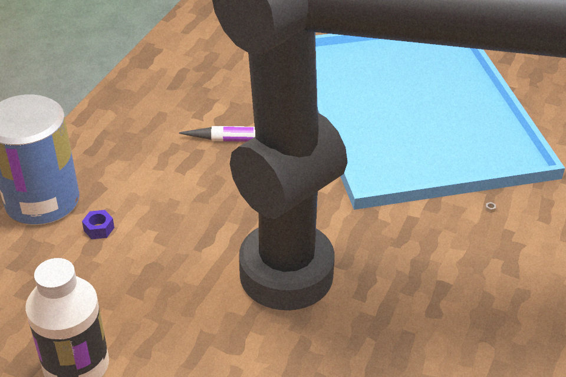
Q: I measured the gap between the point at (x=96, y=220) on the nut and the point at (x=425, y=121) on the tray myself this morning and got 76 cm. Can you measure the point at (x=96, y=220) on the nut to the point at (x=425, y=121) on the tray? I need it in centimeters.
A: 76 cm
